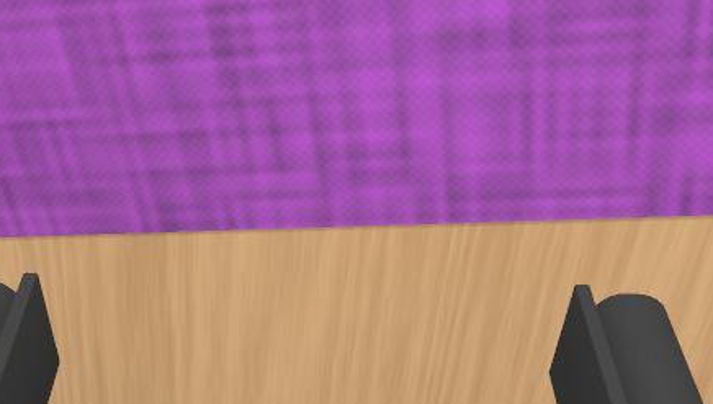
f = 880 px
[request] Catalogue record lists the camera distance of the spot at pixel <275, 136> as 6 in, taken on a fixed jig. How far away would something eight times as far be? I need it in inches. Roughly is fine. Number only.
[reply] 48
